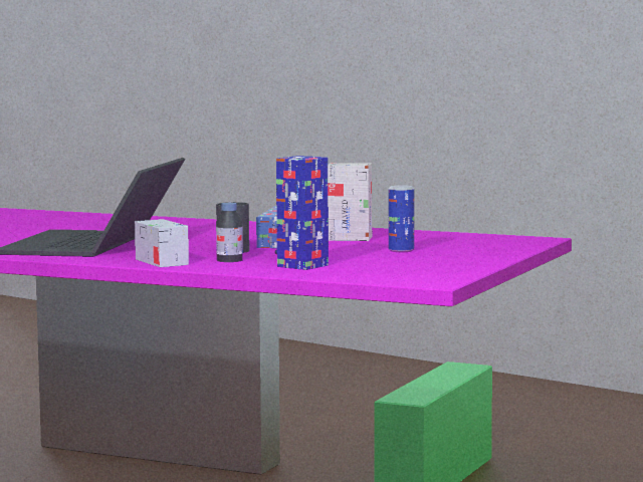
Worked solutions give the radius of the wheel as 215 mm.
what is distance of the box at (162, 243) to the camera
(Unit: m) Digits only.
3.16
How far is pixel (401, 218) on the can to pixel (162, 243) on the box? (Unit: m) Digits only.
0.5
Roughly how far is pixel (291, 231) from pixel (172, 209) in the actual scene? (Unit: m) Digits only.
4.4
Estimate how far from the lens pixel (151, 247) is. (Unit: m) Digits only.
3.19
